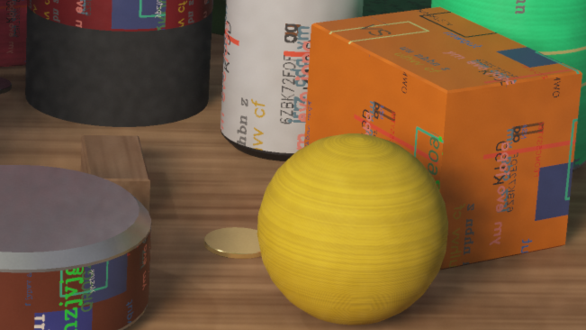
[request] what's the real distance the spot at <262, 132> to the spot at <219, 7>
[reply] About 17 cm.
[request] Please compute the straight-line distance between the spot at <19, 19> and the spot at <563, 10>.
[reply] About 25 cm apart.
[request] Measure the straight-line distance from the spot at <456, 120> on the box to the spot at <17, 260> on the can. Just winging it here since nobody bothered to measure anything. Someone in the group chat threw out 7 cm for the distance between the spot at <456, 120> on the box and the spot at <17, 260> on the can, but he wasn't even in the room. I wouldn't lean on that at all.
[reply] ~17 cm
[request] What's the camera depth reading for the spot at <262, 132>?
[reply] Roughly 89 cm.
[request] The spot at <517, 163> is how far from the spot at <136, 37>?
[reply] About 18 cm, straight-line.
